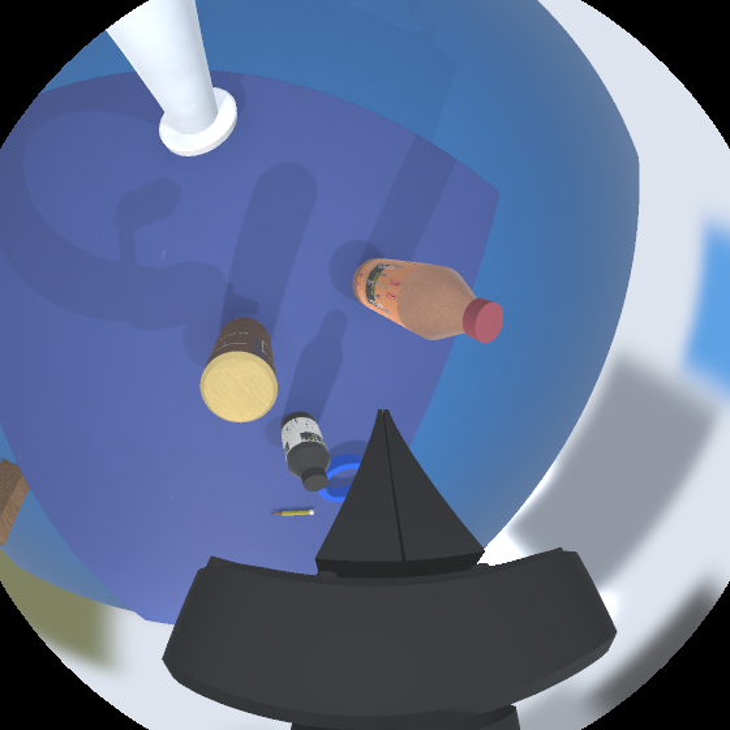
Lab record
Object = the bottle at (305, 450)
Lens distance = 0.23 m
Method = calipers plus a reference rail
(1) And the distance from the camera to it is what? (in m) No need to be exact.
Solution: 0.23 m
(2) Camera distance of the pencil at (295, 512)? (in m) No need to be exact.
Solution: 0.34 m
